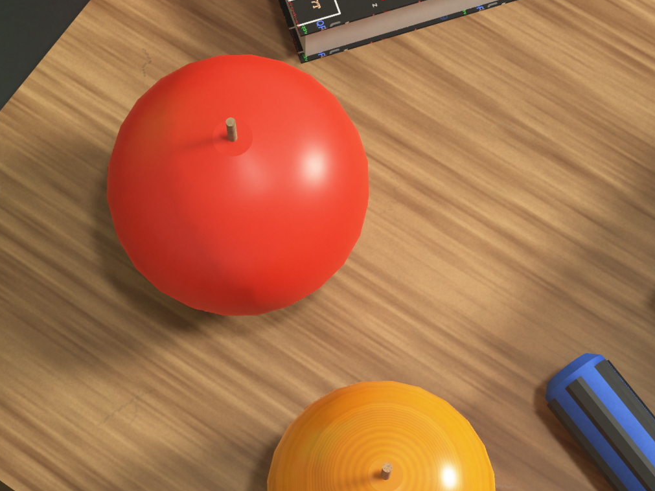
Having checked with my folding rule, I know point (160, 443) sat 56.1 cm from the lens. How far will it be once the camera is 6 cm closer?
50.1 cm.

